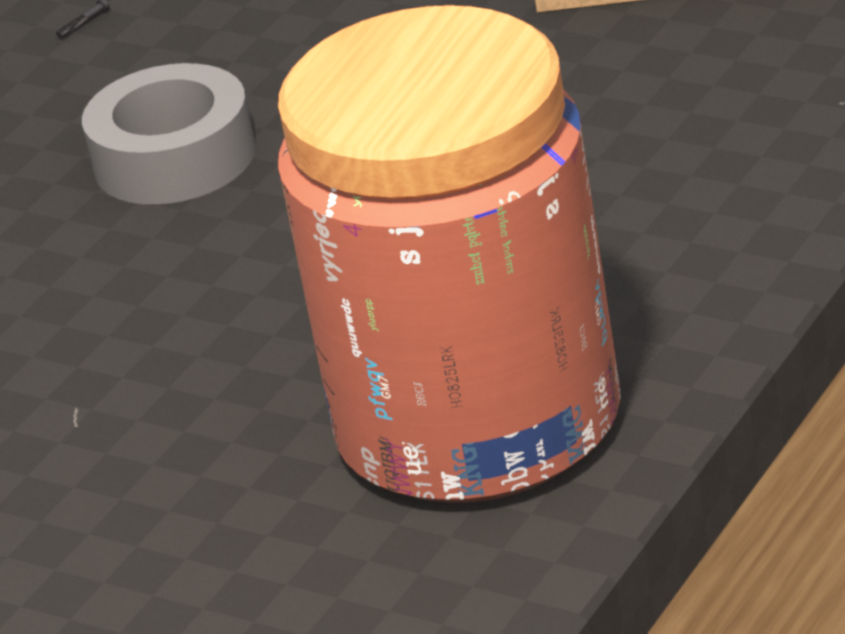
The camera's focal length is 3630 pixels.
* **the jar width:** 7.8 centimetres
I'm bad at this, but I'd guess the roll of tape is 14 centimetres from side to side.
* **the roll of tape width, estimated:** 5 centimetres
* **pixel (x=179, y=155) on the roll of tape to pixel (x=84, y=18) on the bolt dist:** 12.3 centimetres
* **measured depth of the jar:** 91.5 centimetres
